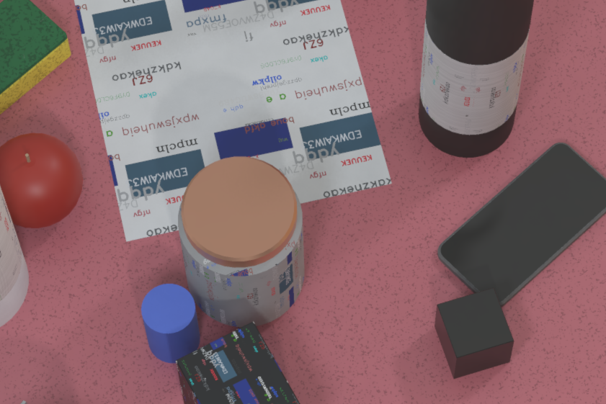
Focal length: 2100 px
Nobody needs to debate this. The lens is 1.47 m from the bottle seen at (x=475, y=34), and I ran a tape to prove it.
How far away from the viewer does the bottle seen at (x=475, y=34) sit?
1.47 m.
